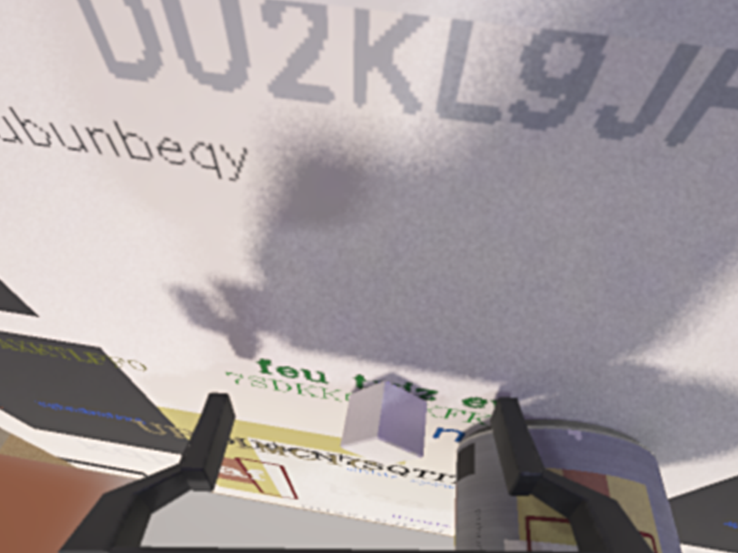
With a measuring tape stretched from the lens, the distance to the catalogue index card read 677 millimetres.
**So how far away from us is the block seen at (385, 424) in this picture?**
About 130 millimetres

